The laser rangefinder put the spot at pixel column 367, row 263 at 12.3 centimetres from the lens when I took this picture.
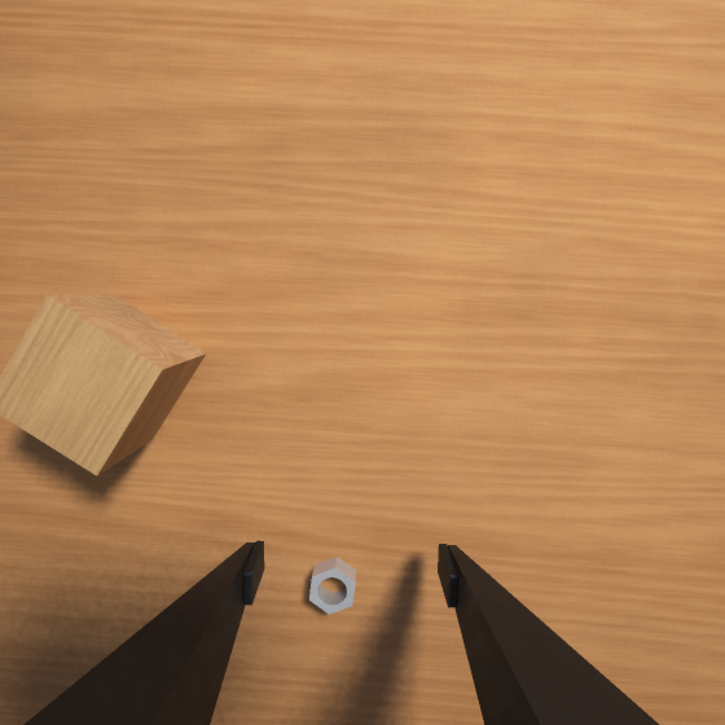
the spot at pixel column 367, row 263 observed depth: 12.3 centimetres
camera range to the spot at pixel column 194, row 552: 13.4 centimetres
